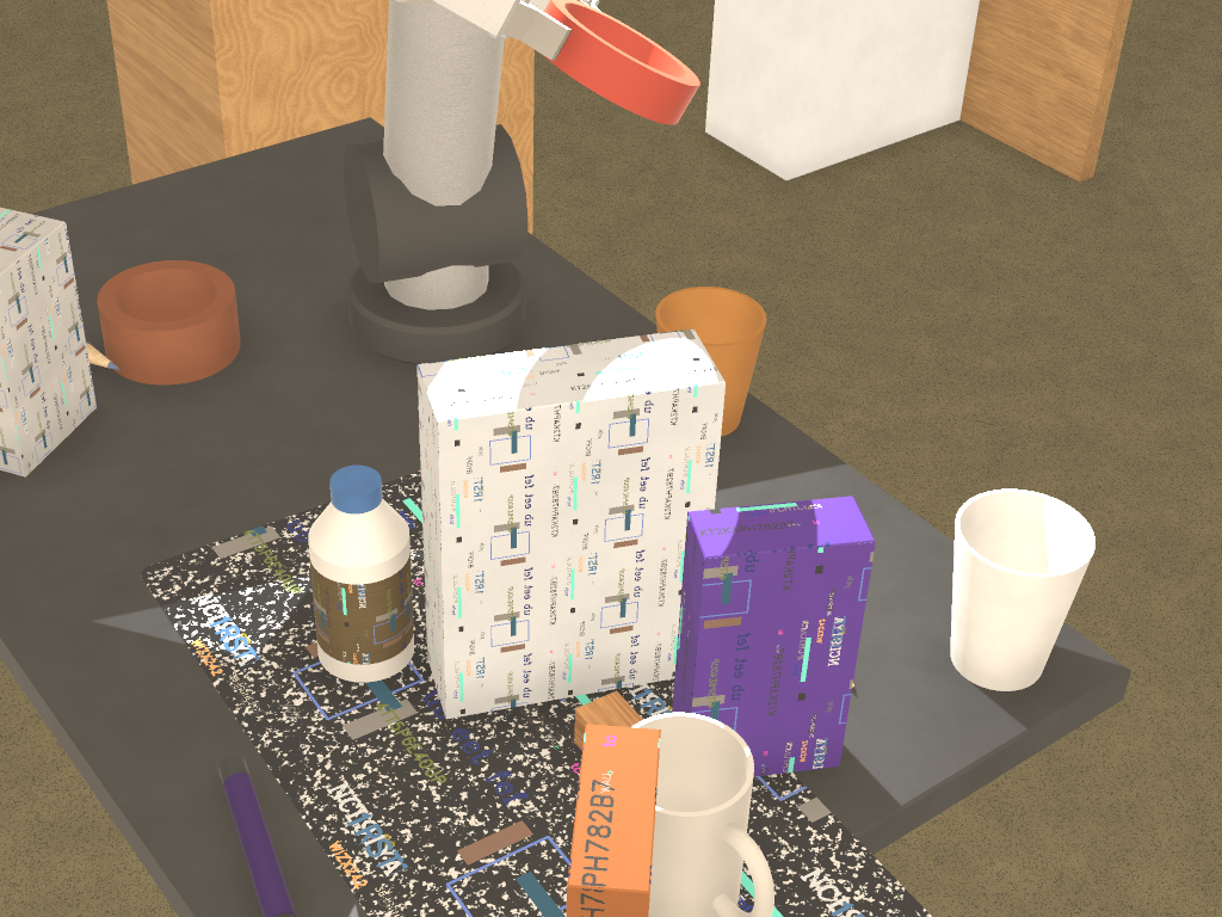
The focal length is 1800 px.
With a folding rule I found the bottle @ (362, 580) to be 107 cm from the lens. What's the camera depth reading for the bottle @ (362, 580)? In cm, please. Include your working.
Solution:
Depth = 107.0 cm (your figure)
Answer: 107.0 cm
